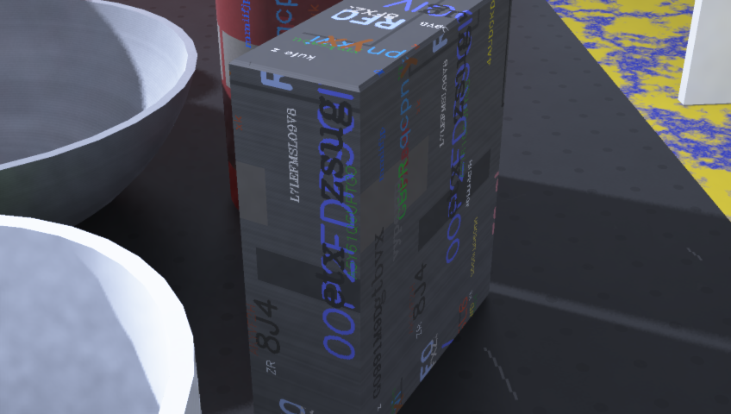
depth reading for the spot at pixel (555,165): 34.4 centimeters
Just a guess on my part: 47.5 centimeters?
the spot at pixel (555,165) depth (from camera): 34.4 centimeters
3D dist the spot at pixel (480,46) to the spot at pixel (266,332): 8.1 centimeters
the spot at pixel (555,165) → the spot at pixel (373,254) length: 16.5 centimeters
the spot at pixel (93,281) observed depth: 14.8 centimeters
